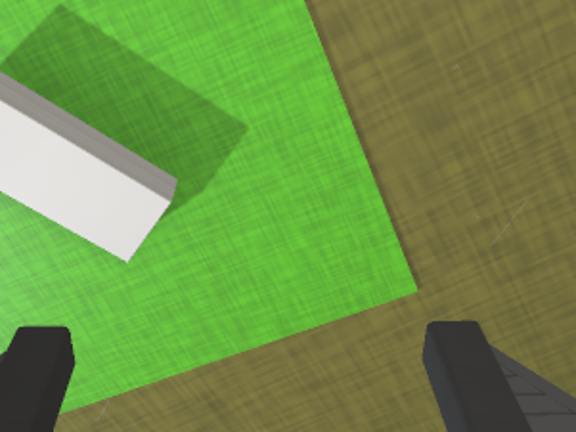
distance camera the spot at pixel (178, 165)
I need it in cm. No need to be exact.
about 35 cm

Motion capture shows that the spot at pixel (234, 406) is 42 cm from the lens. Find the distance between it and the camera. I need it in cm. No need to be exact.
42 cm

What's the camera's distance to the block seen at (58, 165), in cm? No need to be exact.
about 30 cm

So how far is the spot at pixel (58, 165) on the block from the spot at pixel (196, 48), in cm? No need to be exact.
about 9 cm

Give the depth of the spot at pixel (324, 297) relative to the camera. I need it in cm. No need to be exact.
about 38 cm

